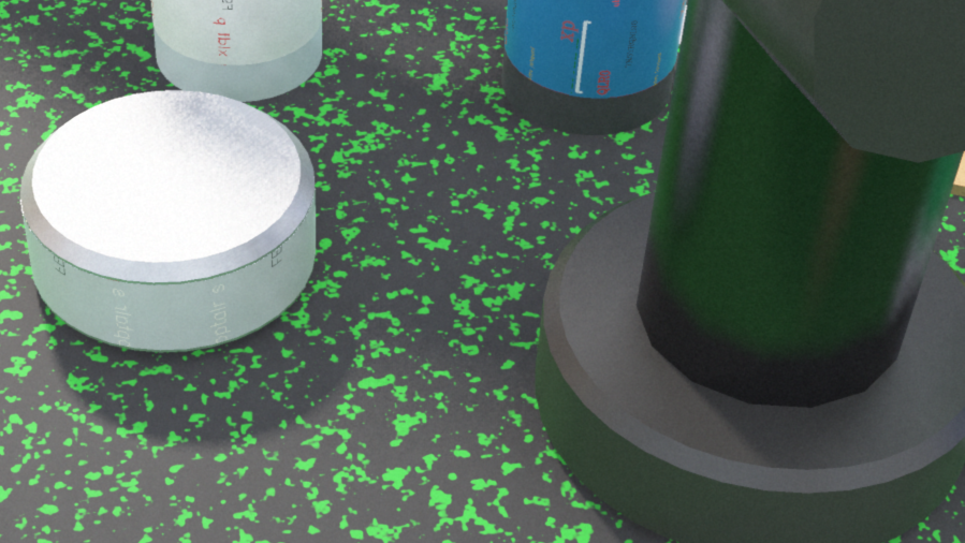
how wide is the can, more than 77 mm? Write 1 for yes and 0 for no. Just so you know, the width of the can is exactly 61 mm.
0
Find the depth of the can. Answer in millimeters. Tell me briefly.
The depth is 372 mm.
